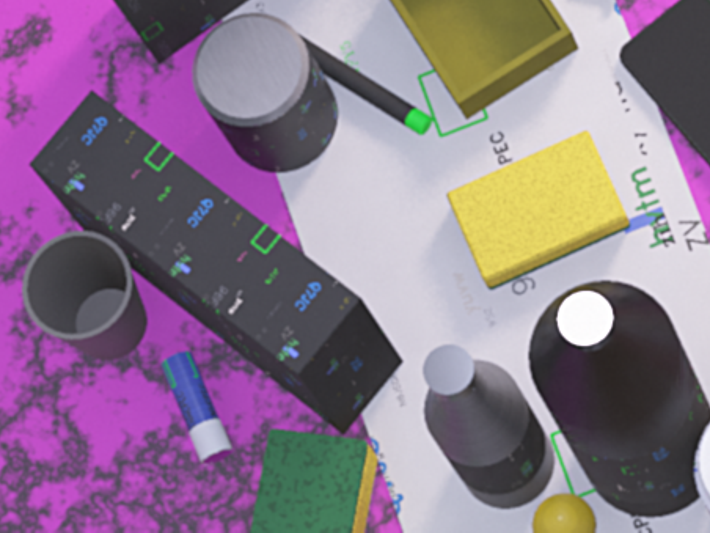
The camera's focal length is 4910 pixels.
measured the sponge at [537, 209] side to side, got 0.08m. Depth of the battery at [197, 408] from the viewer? 3.57m
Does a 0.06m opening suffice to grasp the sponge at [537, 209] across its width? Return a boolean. False
